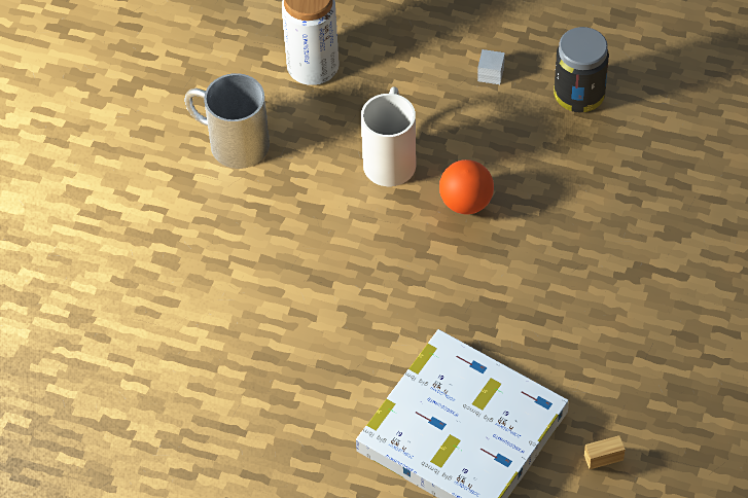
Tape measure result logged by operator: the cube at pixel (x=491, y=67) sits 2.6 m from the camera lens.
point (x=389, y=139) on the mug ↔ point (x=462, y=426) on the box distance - 0.3 m
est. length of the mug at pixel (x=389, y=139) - 0.1 m
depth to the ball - 2.5 m
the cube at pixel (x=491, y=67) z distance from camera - 2.6 m
